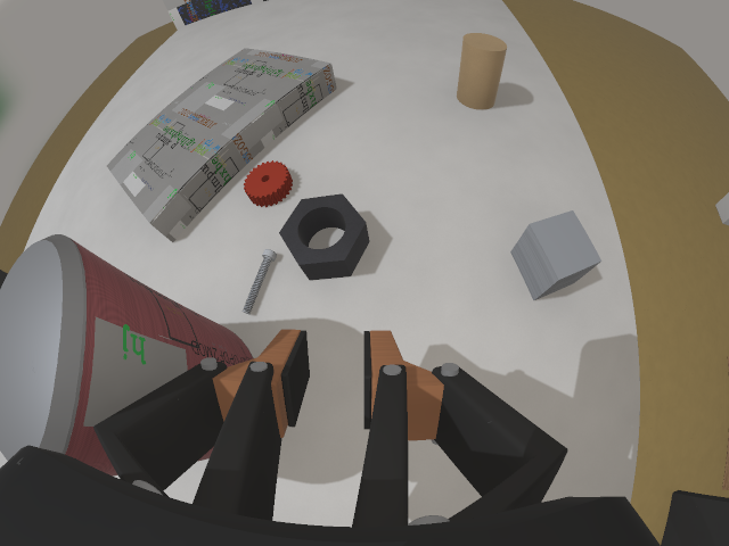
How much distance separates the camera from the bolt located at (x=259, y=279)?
about 161 mm
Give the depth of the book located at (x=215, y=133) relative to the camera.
about 186 mm
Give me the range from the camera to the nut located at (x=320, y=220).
about 166 mm
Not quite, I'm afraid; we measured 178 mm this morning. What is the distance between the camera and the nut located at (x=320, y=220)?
178 mm
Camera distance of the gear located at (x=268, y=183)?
about 193 mm
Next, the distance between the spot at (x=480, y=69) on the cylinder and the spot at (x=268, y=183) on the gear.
about 174 mm
